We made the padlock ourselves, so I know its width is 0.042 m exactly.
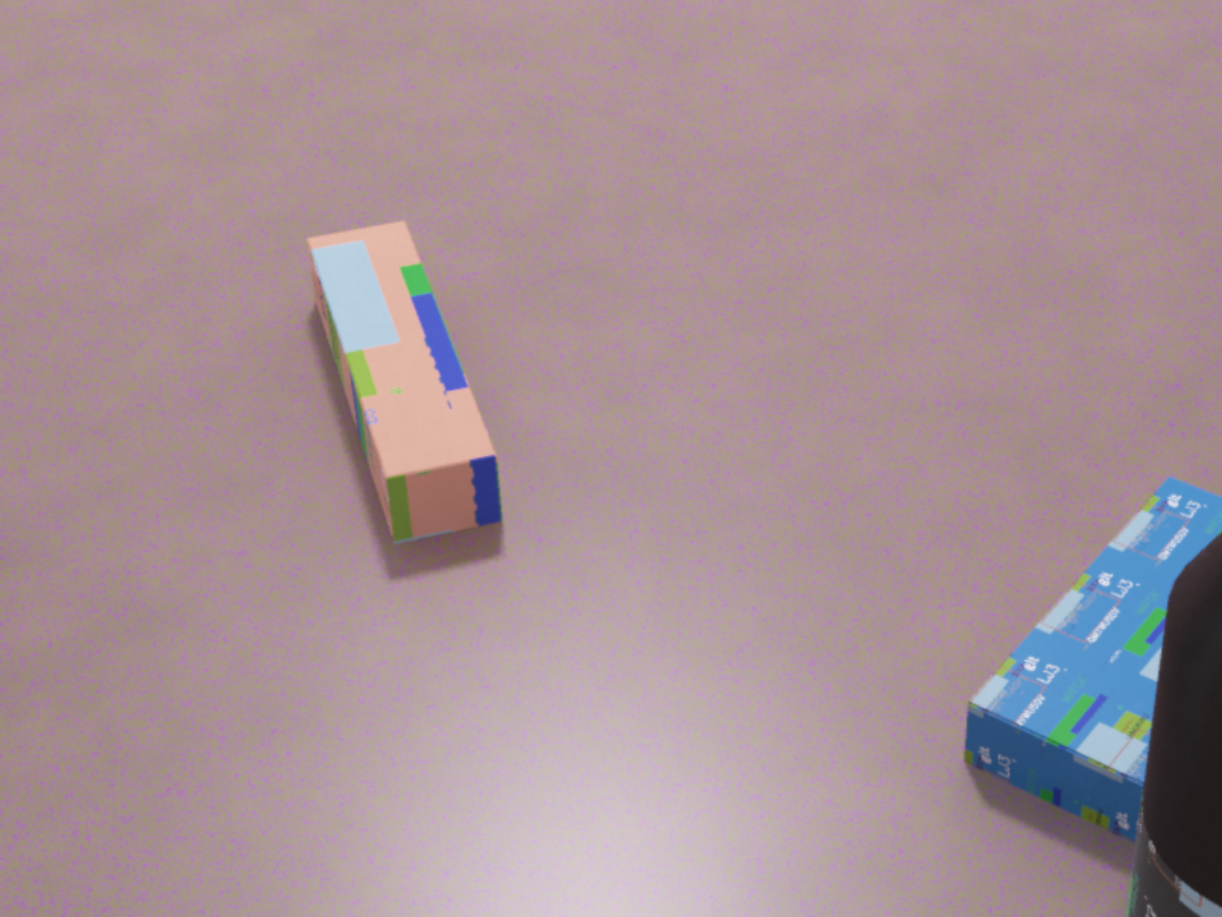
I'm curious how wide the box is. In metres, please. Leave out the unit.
0.053

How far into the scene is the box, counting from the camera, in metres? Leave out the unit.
1.115

